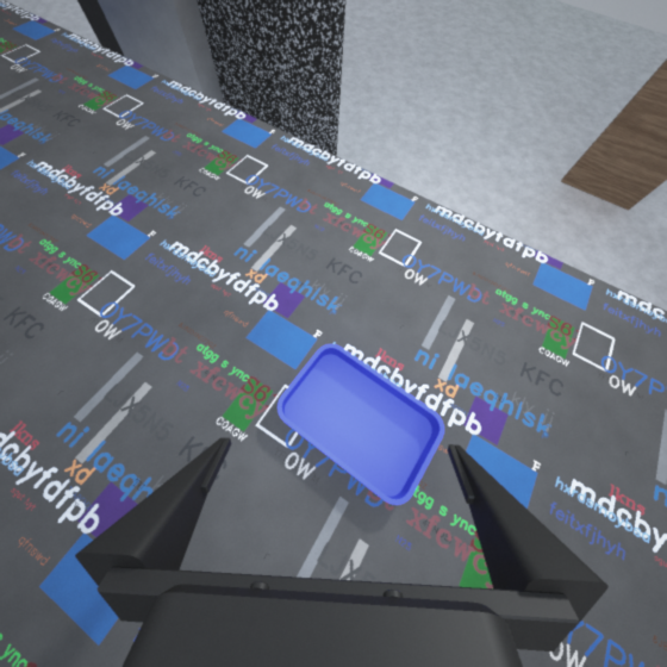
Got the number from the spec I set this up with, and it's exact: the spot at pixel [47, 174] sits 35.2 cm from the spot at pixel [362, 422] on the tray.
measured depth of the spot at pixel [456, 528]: 16.6 cm
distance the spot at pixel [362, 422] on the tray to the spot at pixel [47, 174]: 35.2 cm
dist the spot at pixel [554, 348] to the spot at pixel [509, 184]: 167.9 cm
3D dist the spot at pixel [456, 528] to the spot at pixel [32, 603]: 22.6 cm
